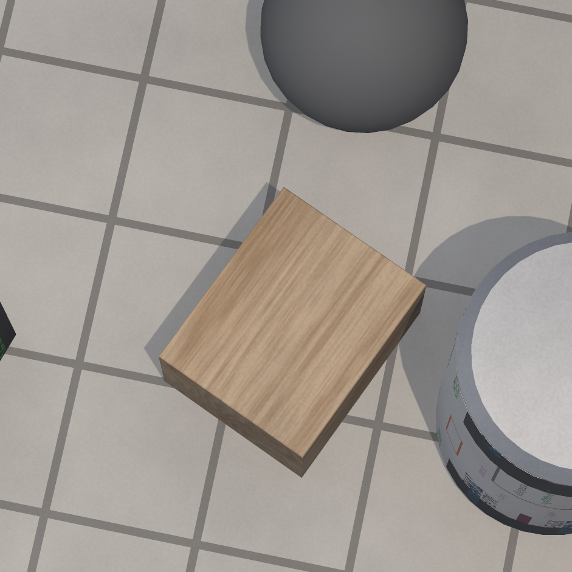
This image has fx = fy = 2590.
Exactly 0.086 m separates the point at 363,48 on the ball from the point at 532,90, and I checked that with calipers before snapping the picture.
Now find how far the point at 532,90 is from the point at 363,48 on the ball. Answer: 0.086 m
